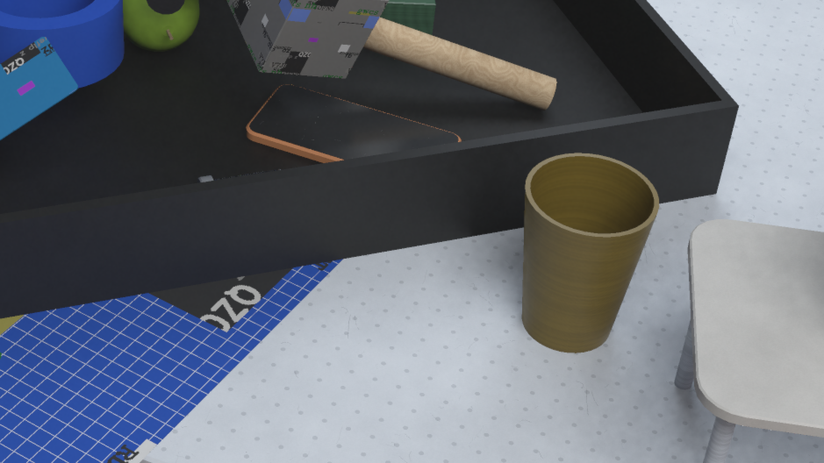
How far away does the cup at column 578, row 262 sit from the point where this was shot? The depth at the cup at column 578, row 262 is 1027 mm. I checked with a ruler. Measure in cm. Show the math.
Depth = 102.7 cm (as stated)
Answer: 102.7 cm
